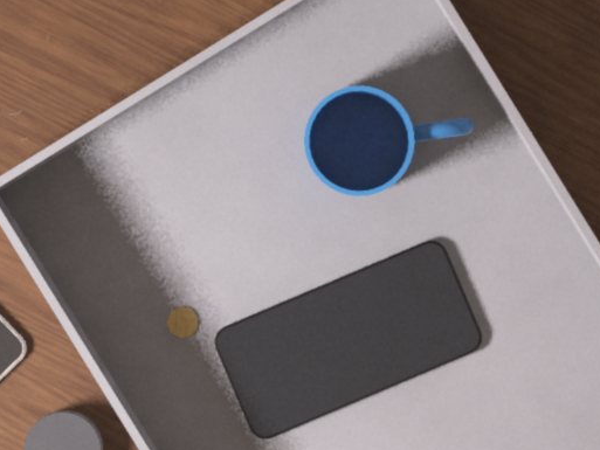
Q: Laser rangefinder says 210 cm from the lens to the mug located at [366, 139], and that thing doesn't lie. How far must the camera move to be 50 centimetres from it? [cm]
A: 160
